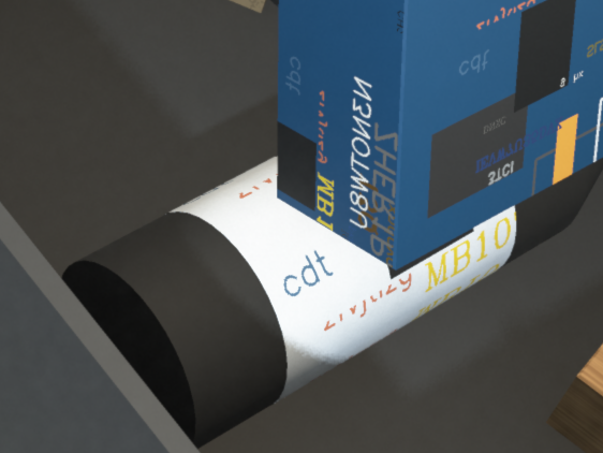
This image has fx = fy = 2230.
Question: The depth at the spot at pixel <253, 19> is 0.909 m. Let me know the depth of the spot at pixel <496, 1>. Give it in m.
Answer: 0.695 m

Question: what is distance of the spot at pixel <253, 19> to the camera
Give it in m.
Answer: 0.909 m

